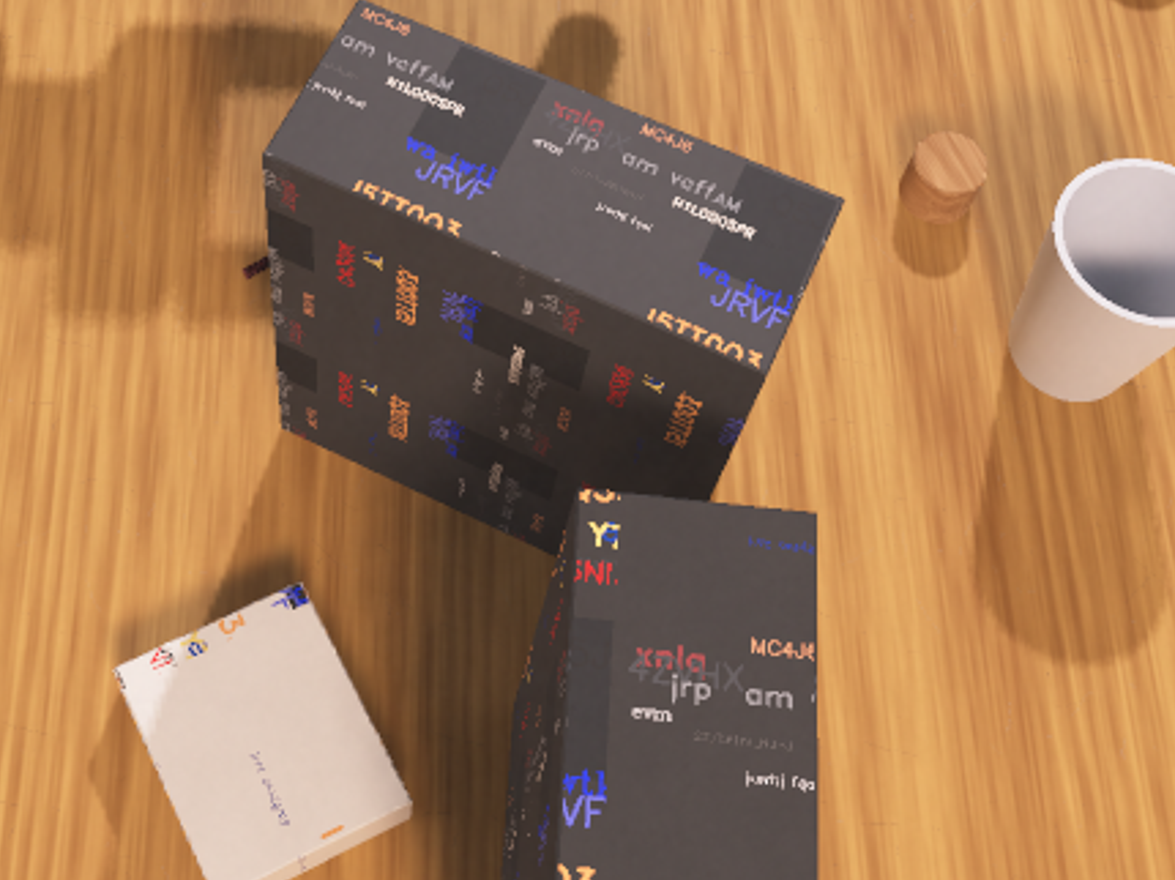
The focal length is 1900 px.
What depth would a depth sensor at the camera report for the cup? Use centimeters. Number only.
71.6

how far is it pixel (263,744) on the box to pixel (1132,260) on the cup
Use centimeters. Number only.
37

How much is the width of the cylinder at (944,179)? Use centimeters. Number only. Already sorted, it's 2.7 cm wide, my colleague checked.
2.7

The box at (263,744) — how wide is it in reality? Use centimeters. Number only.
7

